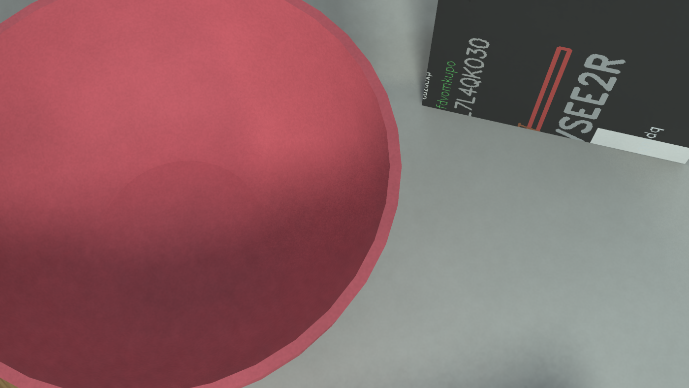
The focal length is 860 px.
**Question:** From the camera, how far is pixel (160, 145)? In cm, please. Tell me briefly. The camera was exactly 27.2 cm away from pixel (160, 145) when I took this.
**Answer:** Depth: 27.2 cm.

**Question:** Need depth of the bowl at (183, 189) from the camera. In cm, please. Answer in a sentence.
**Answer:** The camera is 26.6 cm from the bowl at (183, 189).

